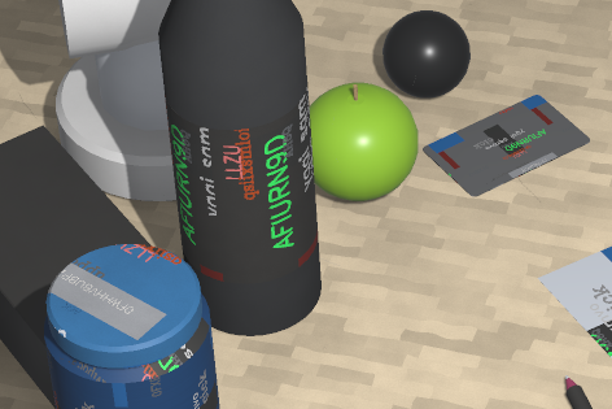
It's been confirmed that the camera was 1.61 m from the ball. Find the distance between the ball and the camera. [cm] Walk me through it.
Depth = 161.0 cm (as stated)
There's nothing to calculate: the depth is 161.0 cm.
